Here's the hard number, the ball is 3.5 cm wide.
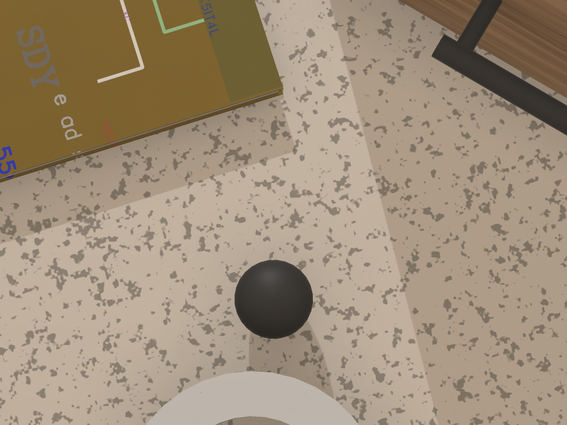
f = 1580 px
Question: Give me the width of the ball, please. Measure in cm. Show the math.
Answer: Actual span: about 3.5 cm (from the question)
No estimate is needed, so the answer is 3.5 cm.
